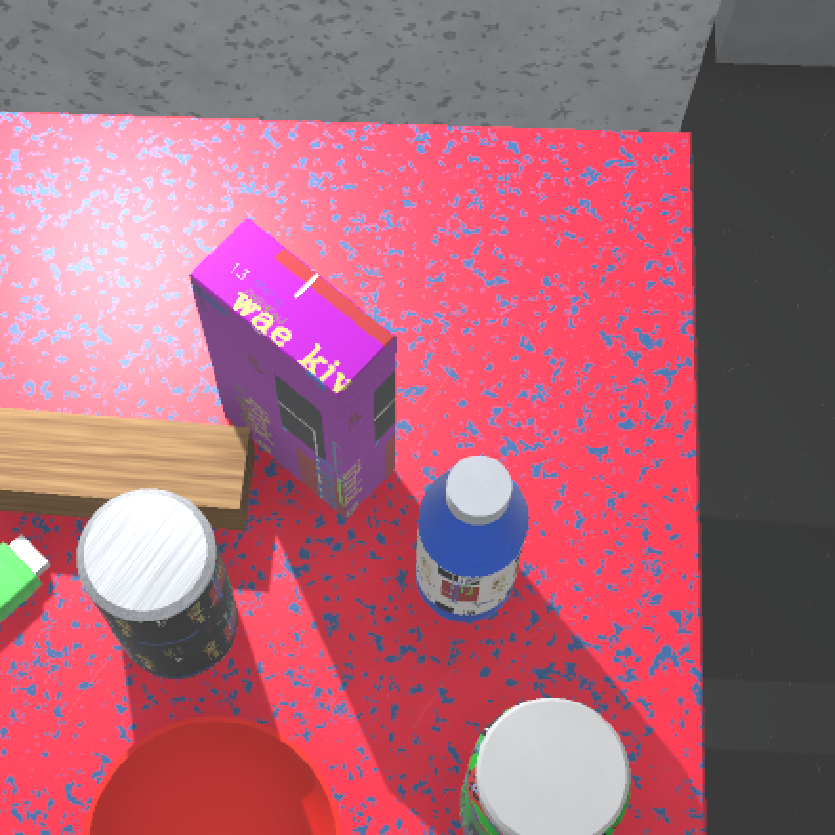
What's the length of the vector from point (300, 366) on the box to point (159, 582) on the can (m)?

0.12

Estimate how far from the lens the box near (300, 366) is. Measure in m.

0.689

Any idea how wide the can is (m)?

0.062

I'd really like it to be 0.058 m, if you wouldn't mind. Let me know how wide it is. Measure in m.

0.062

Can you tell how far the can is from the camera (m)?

0.705

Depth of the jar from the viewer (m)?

0.68

